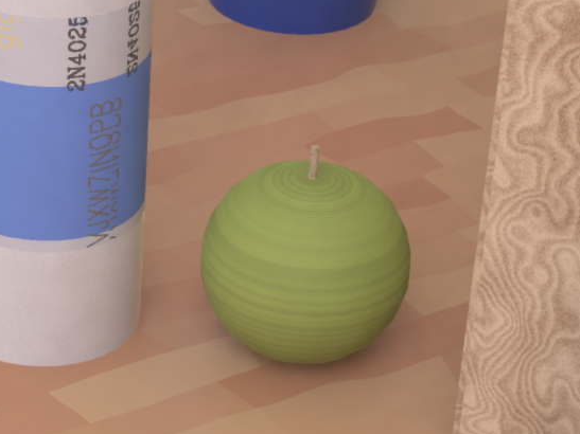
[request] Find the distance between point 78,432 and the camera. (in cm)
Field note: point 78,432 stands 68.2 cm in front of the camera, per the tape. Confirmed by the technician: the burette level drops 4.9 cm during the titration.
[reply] 68.2 cm.
